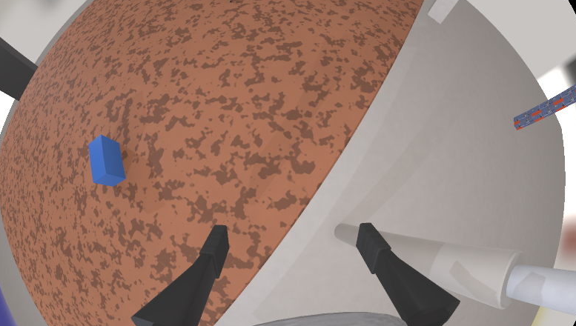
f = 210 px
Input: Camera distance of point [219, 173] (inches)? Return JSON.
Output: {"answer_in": 6.8}
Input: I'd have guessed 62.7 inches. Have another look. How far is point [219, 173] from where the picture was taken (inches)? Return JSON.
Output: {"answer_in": 6.8}
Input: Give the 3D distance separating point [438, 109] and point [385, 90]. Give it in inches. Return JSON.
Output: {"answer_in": 18.6}
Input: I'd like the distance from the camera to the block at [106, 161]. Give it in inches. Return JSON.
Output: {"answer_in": 5.6}
